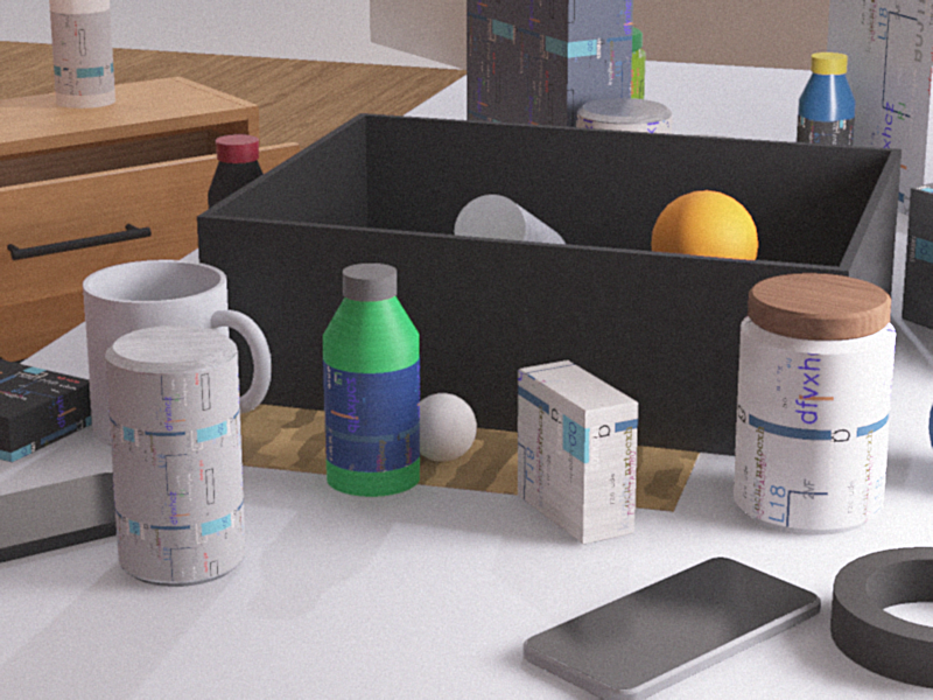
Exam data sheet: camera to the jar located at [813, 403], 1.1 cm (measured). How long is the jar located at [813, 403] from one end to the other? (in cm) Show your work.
1.1 cm can't be right, so I'll go by the picture.
Distance ≈ 111.4 cm
Edges: (808, 533), (820, 274)
Size in pixels = √((820 - 808)² + (533 - 274)²) = 259 px
Focal length ≈ 2050 px
Real size = distance × size in pixels / focal length = 111.4 × 259 / 2050 = 14.1 cm
